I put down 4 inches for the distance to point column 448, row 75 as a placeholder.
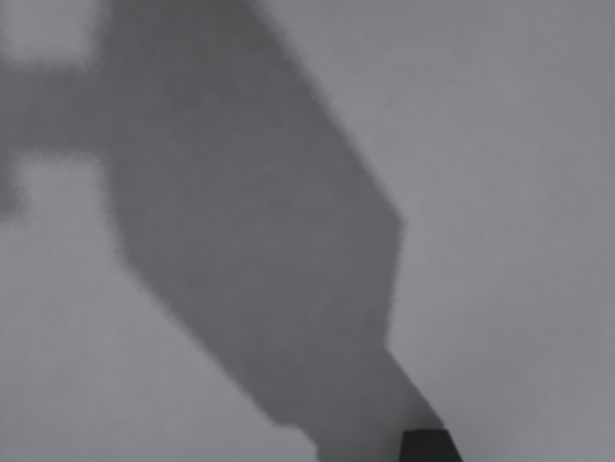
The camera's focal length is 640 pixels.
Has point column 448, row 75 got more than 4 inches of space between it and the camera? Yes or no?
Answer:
no
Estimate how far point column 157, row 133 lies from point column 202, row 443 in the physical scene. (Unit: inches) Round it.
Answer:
2 inches
